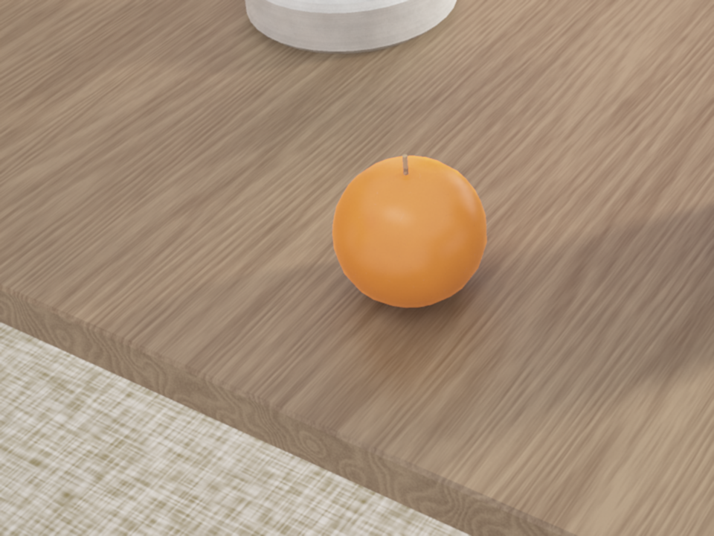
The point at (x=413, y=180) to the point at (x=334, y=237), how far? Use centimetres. 4.9 centimetres
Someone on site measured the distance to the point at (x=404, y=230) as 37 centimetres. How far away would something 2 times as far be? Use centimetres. 74 centimetres
